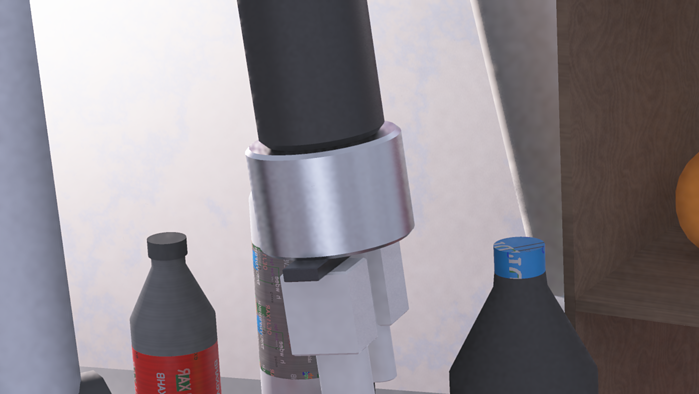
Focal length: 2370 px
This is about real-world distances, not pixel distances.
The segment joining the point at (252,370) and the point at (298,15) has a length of 1.449 meters.
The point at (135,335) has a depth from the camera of 1.786 meters.
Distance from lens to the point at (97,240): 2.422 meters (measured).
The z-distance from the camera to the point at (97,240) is 2.422 meters.
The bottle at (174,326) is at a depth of 1.769 meters.
